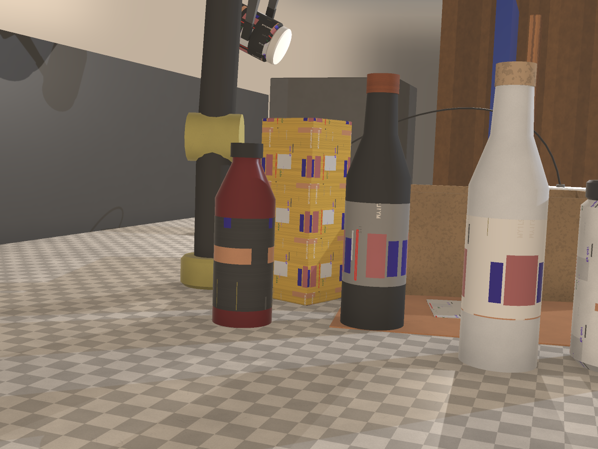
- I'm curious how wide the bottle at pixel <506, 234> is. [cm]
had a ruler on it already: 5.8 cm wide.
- 5.8 cm.
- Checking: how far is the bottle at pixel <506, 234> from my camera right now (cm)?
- 51 cm.
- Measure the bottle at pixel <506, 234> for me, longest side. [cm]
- 23 cm.
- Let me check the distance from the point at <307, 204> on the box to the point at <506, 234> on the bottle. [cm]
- 25.3 cm.
